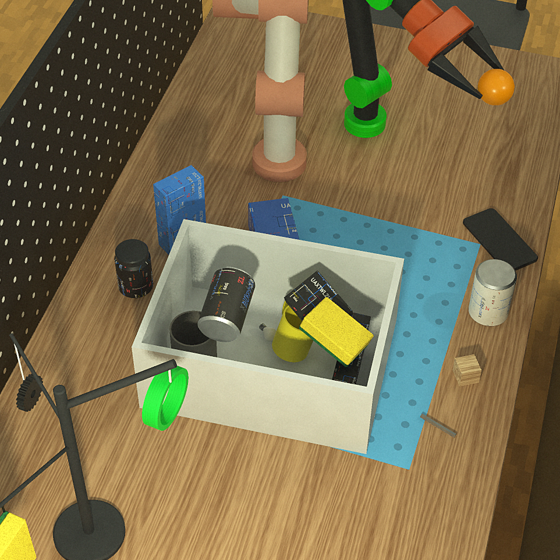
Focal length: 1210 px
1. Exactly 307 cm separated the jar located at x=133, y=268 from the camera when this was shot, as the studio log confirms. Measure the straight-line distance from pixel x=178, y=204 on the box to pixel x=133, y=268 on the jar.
21 cm
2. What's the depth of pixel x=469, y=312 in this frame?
313 cm
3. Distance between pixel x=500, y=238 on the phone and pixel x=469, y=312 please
28 cm
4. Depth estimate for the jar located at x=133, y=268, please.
307 cm
